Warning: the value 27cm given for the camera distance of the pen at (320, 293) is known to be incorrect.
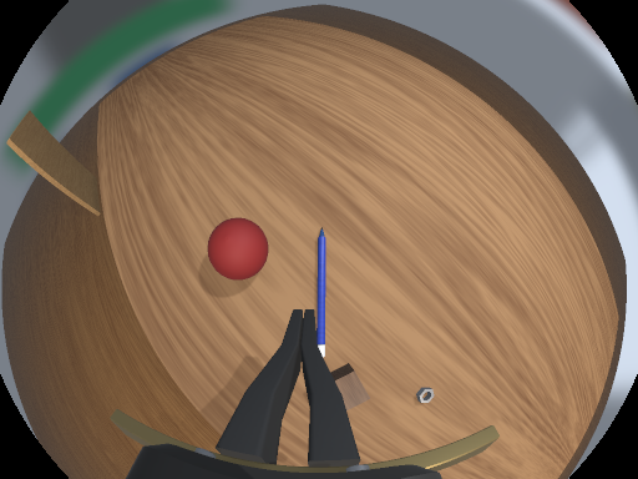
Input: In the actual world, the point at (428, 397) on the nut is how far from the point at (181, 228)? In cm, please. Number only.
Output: 34
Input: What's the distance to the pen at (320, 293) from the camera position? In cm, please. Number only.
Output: 20
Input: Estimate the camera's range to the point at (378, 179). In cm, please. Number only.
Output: 25
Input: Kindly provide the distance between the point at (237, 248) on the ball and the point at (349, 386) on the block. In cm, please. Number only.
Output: 14
